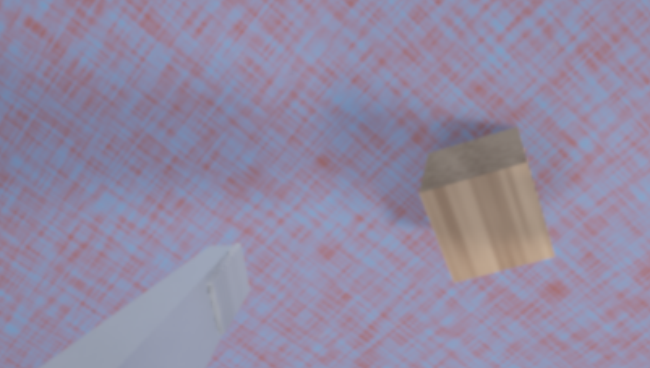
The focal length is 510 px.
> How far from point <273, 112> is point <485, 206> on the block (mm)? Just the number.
81
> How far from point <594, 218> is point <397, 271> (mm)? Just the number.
77
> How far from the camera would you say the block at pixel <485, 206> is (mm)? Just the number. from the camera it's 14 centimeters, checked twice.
140
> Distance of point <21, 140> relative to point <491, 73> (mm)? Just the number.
164
